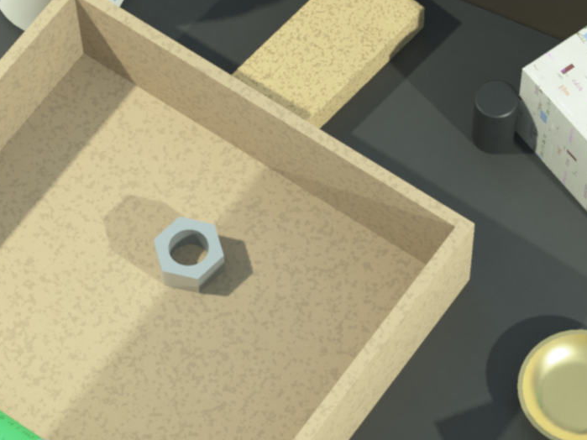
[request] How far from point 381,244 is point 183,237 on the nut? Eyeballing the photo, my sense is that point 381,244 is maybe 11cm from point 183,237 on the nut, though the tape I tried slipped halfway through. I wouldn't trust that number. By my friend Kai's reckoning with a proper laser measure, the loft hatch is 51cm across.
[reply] Close to 12cm.
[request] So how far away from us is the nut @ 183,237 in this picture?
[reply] Roughly 170cm.
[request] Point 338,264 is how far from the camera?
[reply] It's about 170cm away.
